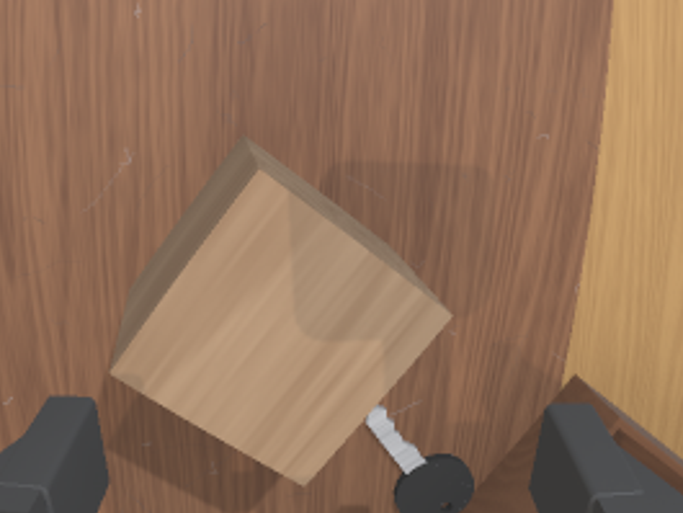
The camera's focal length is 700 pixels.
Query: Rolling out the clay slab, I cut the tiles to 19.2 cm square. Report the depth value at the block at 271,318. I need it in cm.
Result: about 13.5 cm
